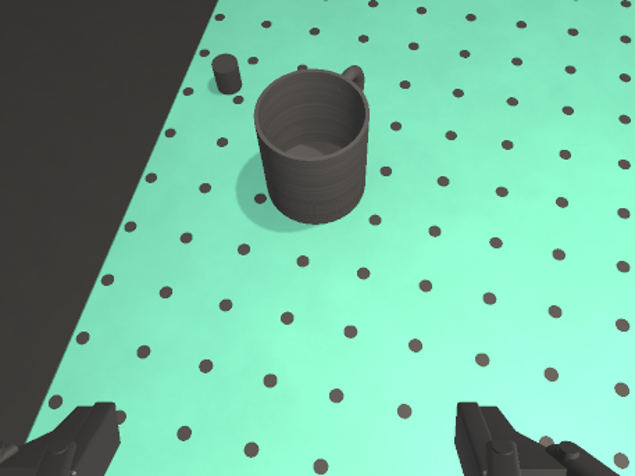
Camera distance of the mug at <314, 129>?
524mm.
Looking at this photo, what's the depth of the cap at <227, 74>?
547mm.
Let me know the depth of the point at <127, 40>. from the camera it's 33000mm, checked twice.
33000mm can't be right. It looks like about 1769mm.
